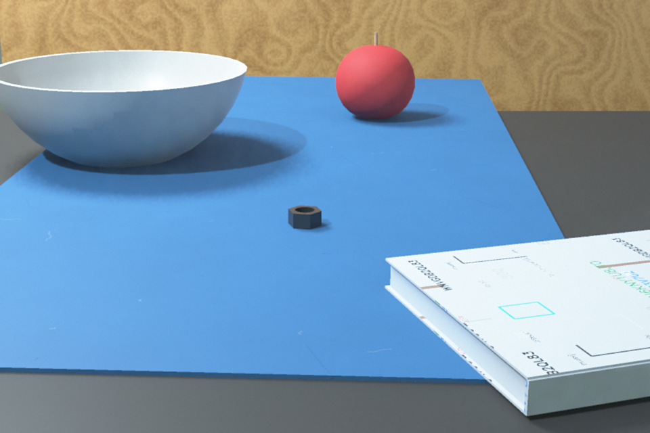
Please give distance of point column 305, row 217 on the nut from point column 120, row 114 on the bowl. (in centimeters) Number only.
14.8

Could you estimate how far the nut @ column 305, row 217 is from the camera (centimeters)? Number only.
58.2

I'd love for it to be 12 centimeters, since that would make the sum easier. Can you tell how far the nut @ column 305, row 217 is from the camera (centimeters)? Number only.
58.2

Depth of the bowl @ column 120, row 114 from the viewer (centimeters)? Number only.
65.7

